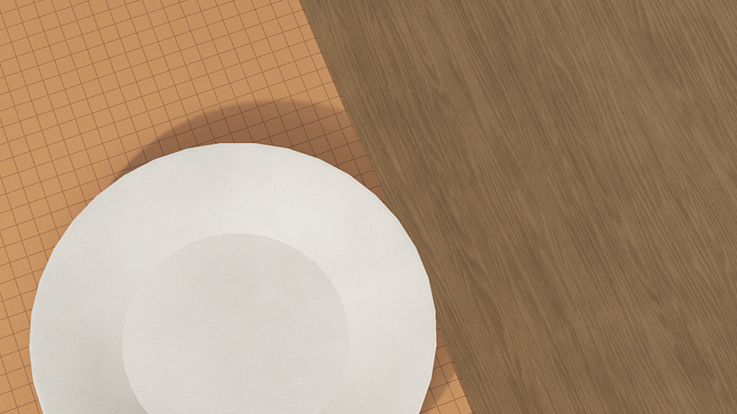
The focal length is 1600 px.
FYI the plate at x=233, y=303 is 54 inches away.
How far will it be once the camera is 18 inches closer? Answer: 36 inches.
